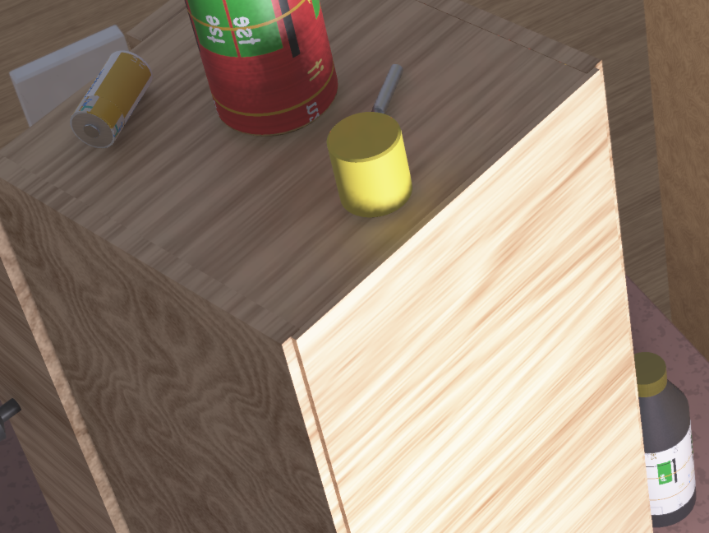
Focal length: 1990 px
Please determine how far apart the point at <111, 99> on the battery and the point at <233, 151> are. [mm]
I'd say 71 millimeters.
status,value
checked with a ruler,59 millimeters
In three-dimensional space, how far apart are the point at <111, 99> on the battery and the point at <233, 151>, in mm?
No need to estimate: it's 59 millimeters.
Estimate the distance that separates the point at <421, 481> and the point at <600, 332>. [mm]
I get 127 millimeters.
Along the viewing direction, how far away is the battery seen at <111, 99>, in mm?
865 millimeters.
